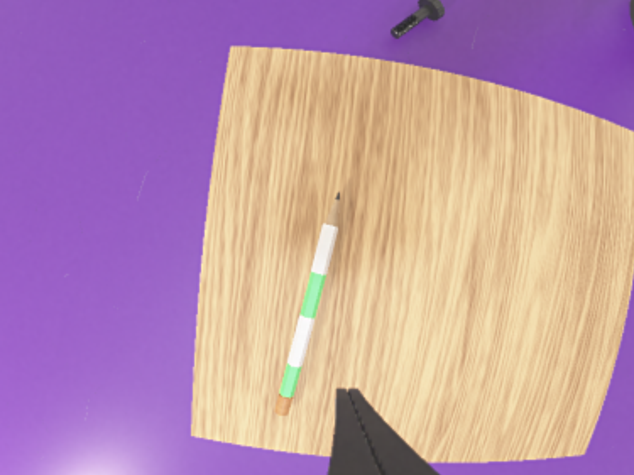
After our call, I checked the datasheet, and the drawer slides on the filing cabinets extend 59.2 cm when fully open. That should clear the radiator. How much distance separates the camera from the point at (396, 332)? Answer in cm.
24.1 cm
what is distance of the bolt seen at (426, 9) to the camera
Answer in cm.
22.3 cm
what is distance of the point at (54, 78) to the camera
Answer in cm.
23.4 cm
